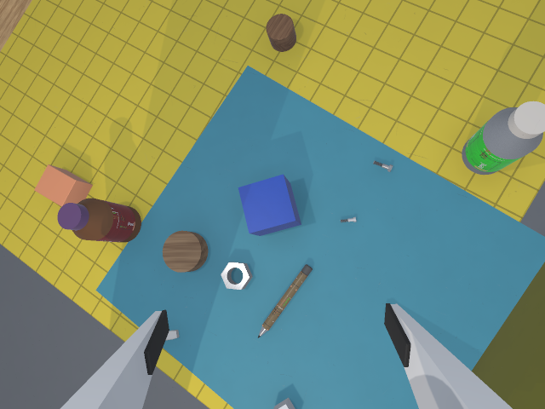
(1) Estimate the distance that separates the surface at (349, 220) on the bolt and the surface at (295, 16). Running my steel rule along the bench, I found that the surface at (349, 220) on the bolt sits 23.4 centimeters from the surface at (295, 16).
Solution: 23.4 centimeters
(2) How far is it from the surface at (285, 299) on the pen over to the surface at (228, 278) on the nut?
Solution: 6.2 centimeters
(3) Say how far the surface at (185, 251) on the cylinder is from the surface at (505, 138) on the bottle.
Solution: 29.9 centimeters
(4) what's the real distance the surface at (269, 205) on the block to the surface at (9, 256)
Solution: 119.4 centimeters
